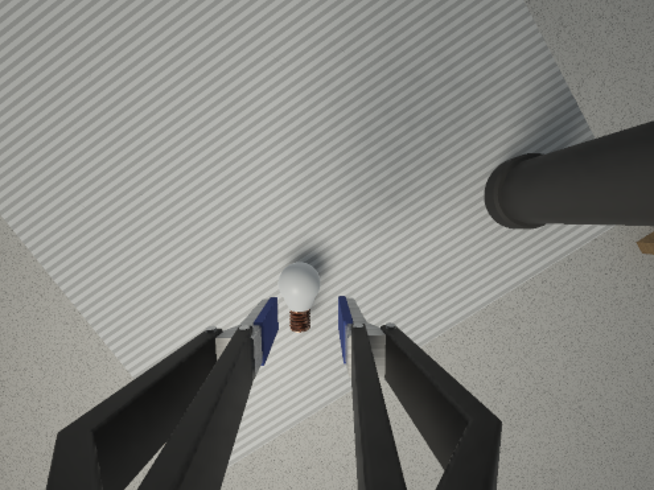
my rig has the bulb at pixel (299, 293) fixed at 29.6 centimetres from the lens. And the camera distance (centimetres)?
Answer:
29.6 centimetres
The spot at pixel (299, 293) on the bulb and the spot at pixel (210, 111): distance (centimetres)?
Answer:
27.8 centimetres
